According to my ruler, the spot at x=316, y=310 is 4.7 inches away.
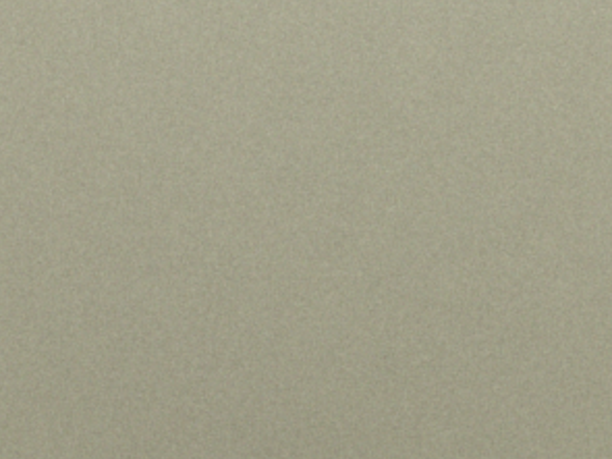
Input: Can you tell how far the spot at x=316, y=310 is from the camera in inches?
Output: 4.7 inches.
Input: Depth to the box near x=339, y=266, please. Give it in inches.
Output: Approximately 4.6 inches.
